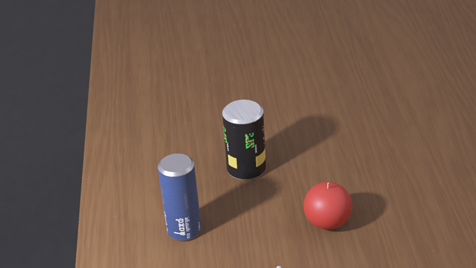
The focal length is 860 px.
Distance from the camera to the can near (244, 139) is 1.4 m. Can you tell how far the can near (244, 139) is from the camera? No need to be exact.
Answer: 1.4 m
